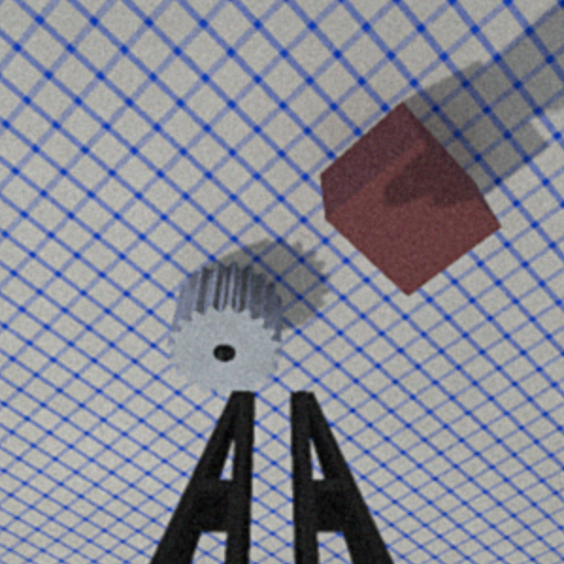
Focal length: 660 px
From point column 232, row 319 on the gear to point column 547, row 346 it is 10.8 centimetres.
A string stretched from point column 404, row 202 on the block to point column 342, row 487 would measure 8 centimetres.
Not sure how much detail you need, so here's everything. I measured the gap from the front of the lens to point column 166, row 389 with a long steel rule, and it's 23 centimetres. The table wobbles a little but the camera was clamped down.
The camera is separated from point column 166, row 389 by 23 centimetres.
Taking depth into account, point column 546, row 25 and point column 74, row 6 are 11.8 centimetres apart.
